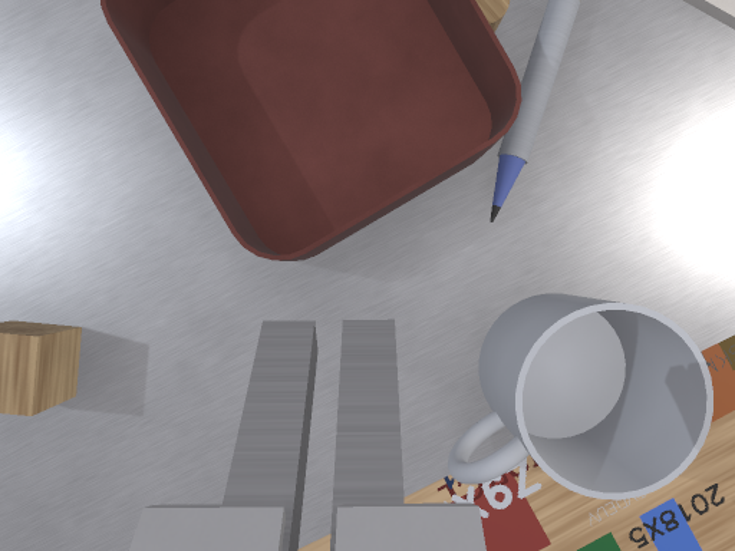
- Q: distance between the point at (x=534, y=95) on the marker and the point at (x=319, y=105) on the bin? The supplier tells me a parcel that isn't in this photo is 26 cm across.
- 11.9 cm
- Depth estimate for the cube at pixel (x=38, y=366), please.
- 26.7 cm
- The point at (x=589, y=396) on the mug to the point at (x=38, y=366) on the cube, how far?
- 29.7 cm
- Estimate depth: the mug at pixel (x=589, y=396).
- 30.2 cm
